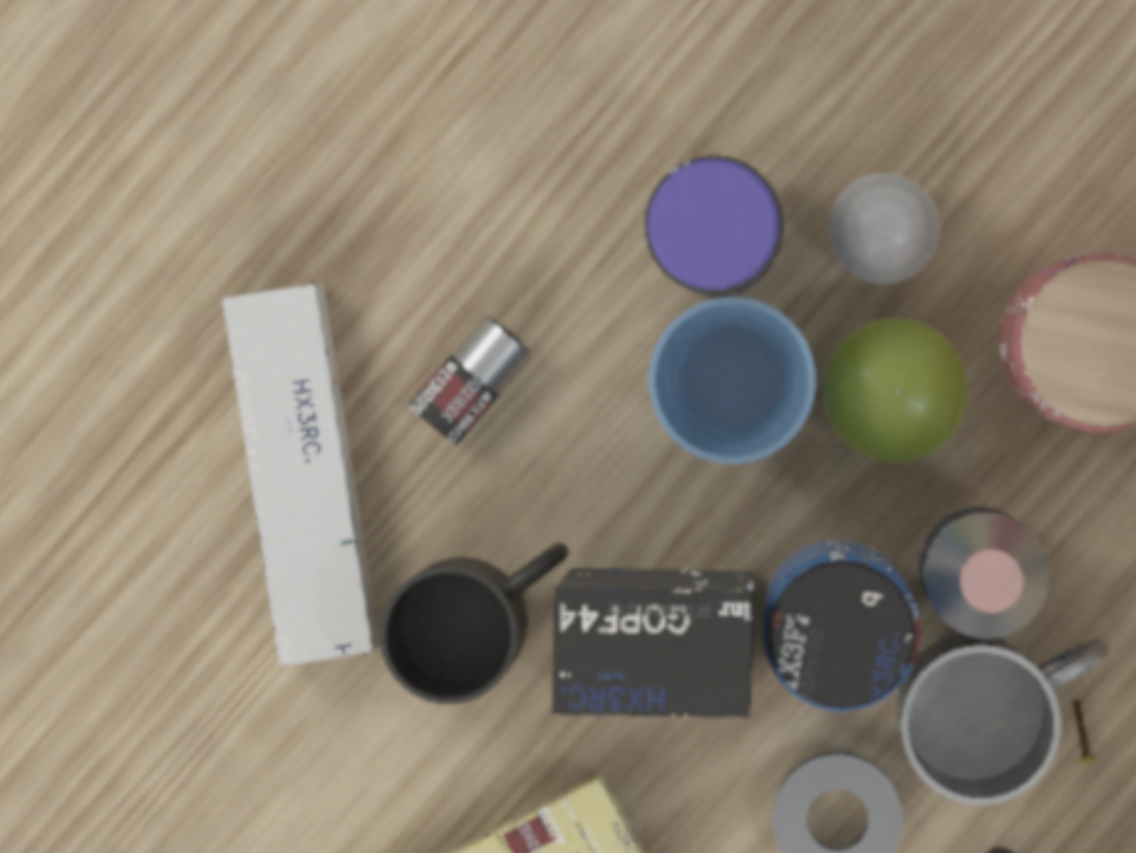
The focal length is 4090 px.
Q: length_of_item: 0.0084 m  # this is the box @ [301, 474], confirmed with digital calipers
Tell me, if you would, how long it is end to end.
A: Roughly 0.19 m. The 0.0084 m figure must have the wrong number or unit.
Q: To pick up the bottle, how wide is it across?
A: 0.07 m
